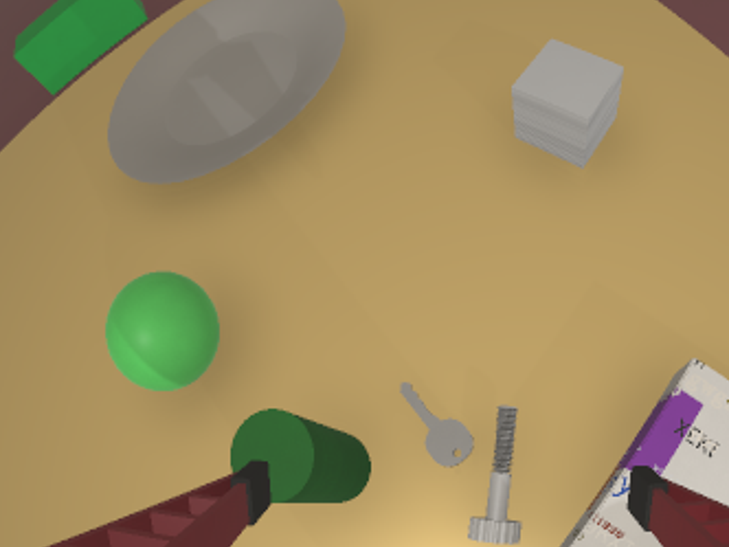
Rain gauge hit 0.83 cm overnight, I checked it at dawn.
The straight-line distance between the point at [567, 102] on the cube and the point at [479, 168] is 6.9 cm.
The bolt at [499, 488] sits 22.1 cm from the camera.
